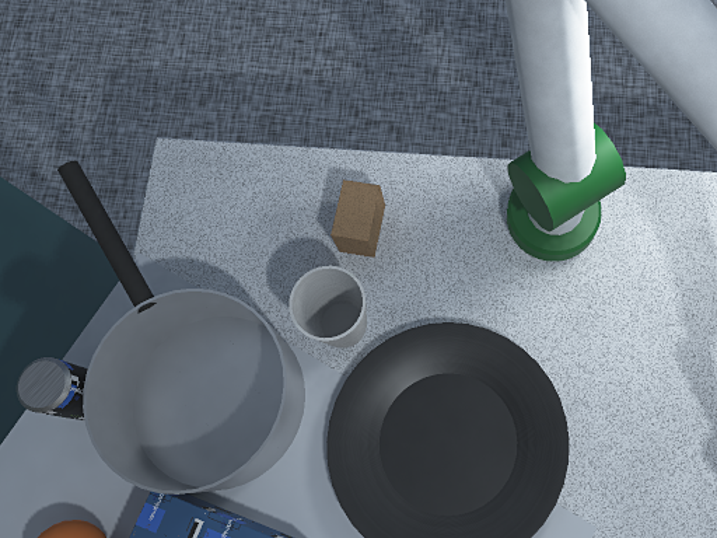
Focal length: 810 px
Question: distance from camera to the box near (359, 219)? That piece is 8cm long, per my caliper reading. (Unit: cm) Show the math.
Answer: True size ≈ 8.0 cm (as stated)
Opposite edges: (351, 252), (365, 184)
Size in pixels = √((365 - 351)² + (252 - 184)²) = 69 px
Depth = focal length · true size / size in pixels = 810 · 8.0 / 69 = 93.9 cm
